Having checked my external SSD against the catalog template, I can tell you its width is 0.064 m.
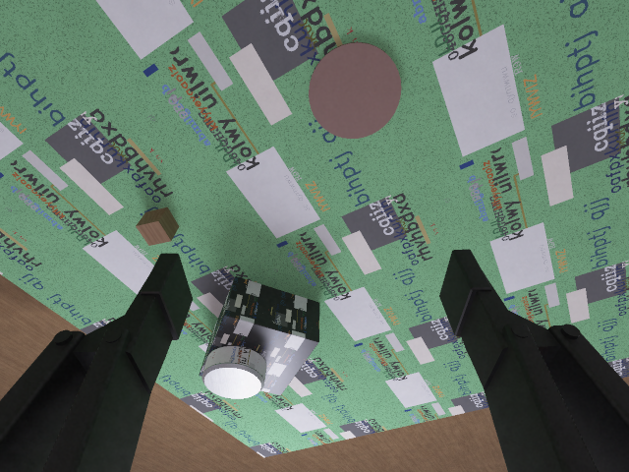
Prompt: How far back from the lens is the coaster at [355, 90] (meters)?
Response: 0.353

